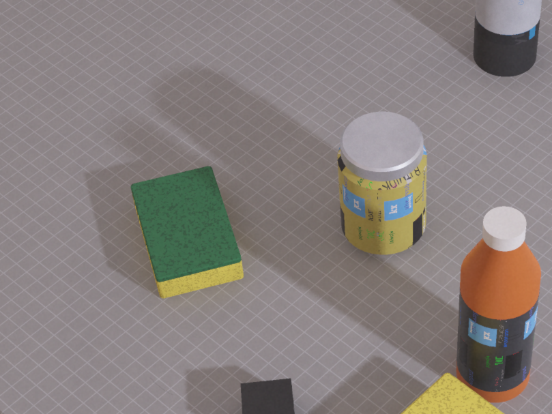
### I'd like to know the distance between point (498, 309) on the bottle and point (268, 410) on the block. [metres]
The 3D distance between point (498, 309) on the bottle and point (268, 410) on the block comes to 0.195 metres.

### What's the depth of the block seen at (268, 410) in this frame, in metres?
The block seen at (268, 410) has a depth from the camera of 1.086 metres.

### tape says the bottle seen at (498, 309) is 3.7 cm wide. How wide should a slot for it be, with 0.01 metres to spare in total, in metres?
That would be 0.047 metres.

